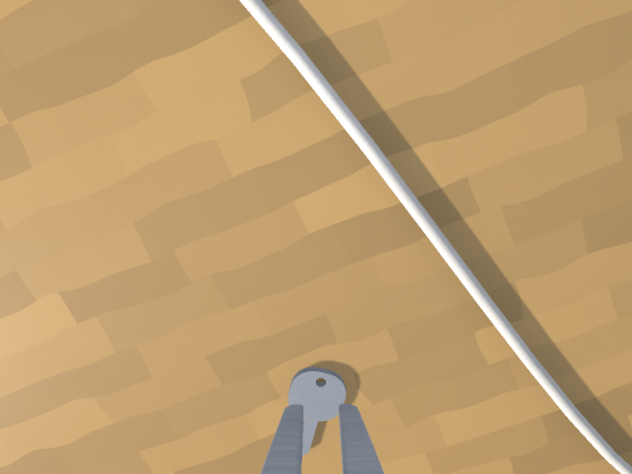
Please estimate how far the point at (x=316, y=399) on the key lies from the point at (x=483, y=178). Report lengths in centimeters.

Approximately 10.3 centimeters.

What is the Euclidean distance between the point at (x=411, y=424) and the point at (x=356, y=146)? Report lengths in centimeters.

Approximately 11.3 centimeters.

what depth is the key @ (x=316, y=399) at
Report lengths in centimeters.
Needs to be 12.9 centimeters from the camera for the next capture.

Approximately 18.3 centimeters.

